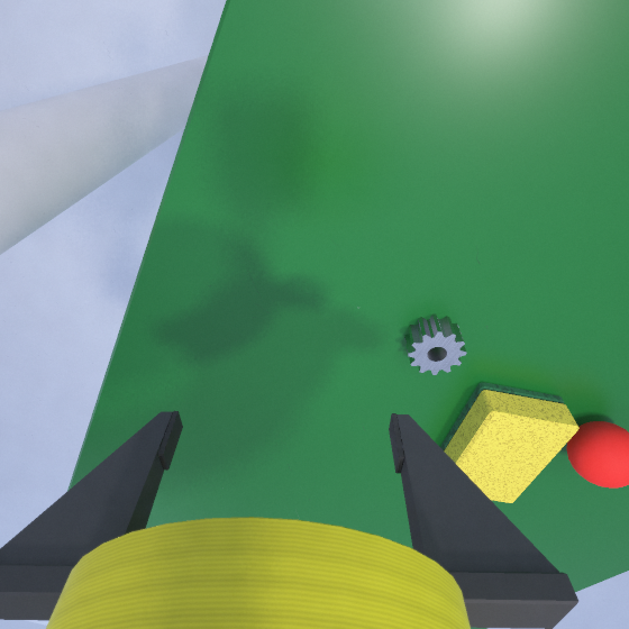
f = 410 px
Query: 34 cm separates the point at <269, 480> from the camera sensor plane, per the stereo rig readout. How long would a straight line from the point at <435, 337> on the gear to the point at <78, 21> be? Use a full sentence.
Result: Going straight from the point at <435, 337> on the gear to the point at <78, 21> covers 108.6 cm.
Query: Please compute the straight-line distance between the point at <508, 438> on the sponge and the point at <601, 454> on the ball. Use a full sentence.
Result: A straight line from the point at <508, 438> on the sponge to the point at <601, 454> on the ball would be 5.6 cm long.
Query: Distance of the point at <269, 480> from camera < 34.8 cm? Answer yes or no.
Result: Yes
